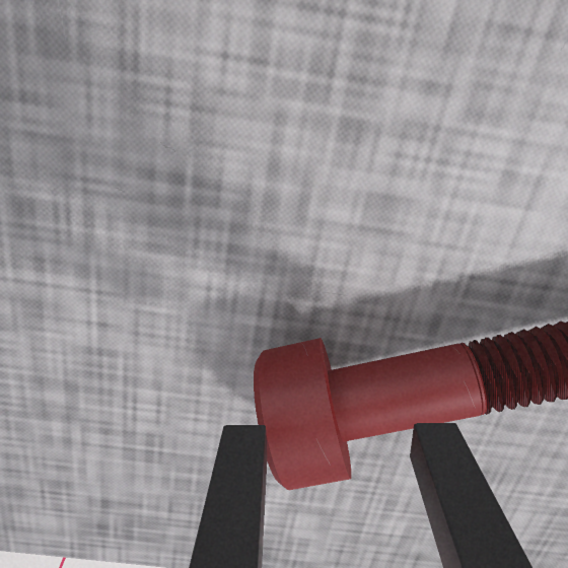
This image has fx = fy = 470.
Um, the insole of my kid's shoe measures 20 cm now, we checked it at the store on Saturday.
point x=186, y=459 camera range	17 cm
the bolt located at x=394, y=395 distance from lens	12 cm
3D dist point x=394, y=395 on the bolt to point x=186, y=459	8 cm
